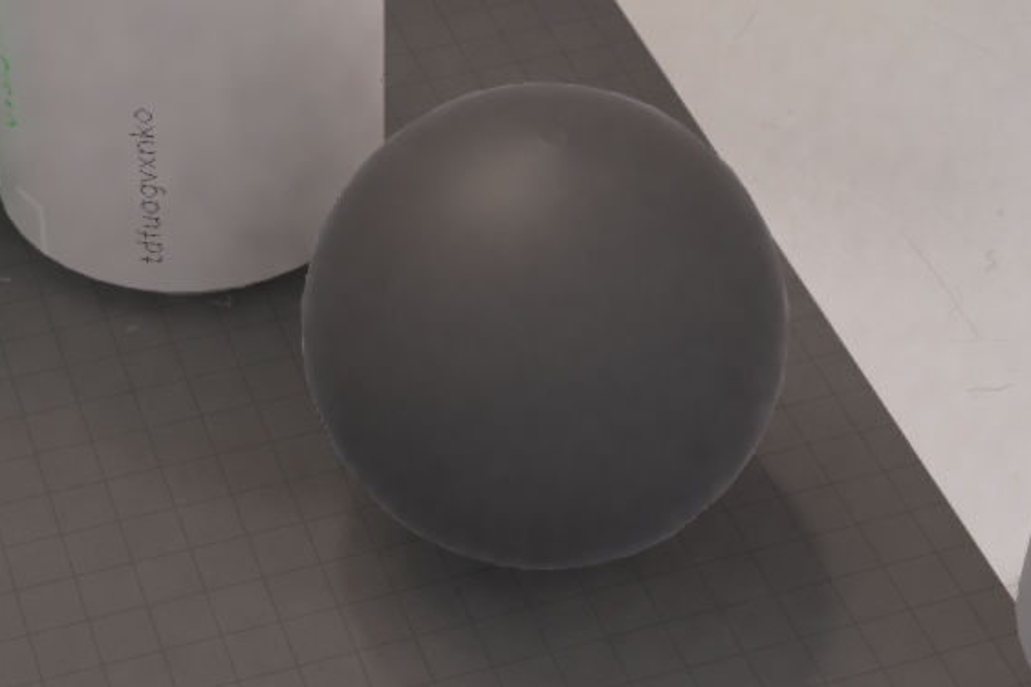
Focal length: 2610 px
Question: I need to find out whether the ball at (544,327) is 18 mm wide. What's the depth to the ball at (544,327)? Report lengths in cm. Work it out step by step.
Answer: Real size ≈ 6.4 cm
Opposite edges: (303, 326), (788, 326)
Size in the image = 788 - 303 = 485 px
Distance = focal length × real size / size in the image = 2610 × 6.4 / 485 = 34.4 cm
